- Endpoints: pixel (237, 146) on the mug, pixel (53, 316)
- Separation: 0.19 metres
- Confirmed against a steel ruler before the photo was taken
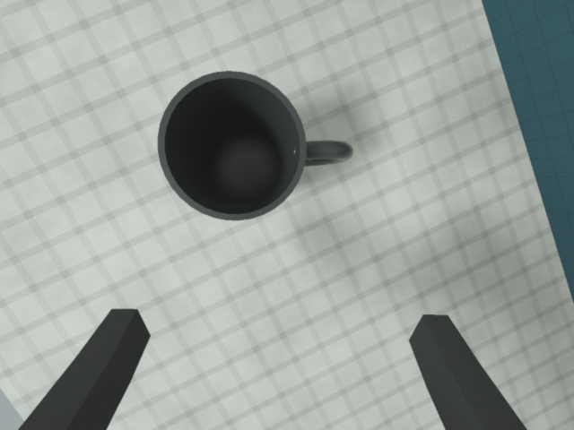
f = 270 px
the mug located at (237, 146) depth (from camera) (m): 0.2
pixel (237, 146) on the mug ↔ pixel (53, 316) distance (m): 0.19
